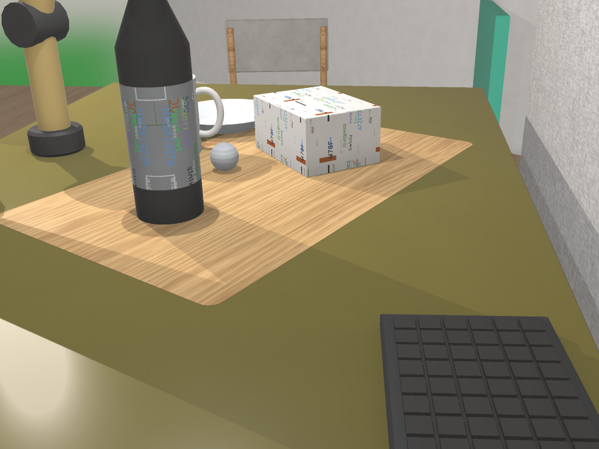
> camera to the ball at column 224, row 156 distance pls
85.1 cm.
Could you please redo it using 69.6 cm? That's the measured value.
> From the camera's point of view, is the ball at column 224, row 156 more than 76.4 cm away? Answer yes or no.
No.
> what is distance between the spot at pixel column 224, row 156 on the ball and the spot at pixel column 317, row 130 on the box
10.4 cm.
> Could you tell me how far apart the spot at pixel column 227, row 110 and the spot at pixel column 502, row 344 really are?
63.4 cm.
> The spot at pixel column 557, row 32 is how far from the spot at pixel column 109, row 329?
72.8 cm.
